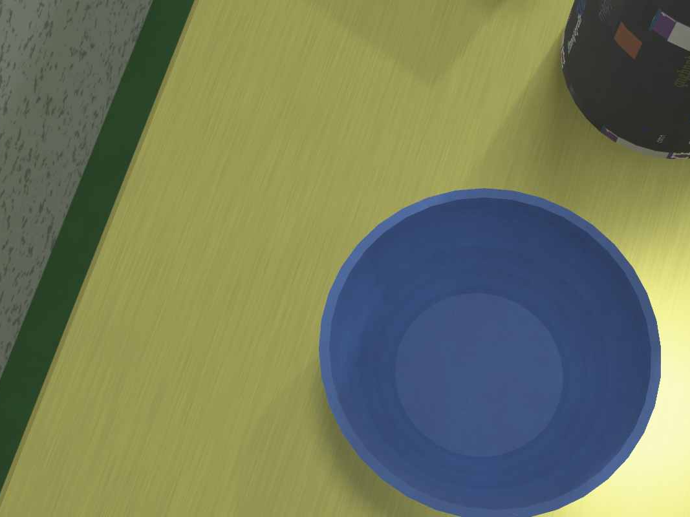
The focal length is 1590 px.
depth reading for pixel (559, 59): 53.1 cm
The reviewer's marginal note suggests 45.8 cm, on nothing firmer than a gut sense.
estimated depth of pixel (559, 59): 53.1 cm
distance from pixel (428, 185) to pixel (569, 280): 5.8 cm
